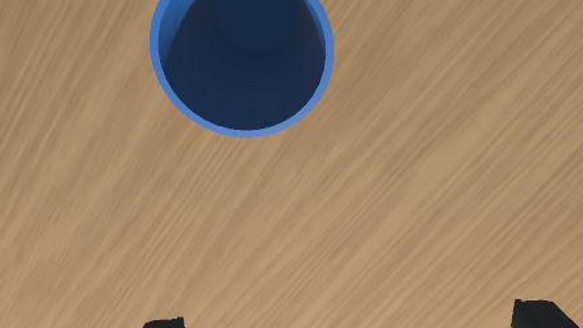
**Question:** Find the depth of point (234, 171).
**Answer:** About 31.2 centimeters

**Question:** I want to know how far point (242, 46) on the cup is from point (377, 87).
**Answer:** About 7.2 centimeters

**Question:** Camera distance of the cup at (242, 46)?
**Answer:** About 27.6 centimeters

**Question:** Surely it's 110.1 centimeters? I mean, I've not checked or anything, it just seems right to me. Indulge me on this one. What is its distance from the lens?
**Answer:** About 27.6 centimeters

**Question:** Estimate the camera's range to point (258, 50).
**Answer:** About 27.7 centimeters

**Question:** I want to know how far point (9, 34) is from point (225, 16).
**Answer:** About 10.7 centimeters

